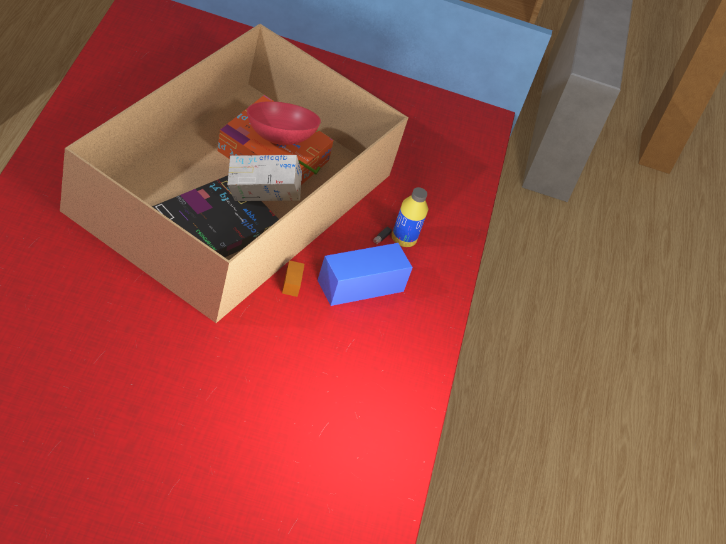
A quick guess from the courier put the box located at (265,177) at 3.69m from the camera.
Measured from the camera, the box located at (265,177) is 2.59m away.
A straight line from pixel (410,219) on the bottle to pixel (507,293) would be 1.19m long.
